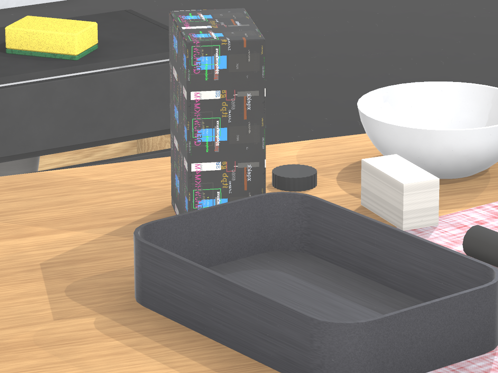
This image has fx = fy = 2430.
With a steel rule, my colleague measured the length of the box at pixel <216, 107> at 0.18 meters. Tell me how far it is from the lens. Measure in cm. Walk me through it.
Physical span = 18.0 cm (from the question)
Edges: (216, 9), (219, 203)
Apparent span = √((219 − 216)² + (203 − 9)²) = 194 px
Depth = focal length × physical span / apparent span = 2430 × 18.0 / 194 = 225.5 cm
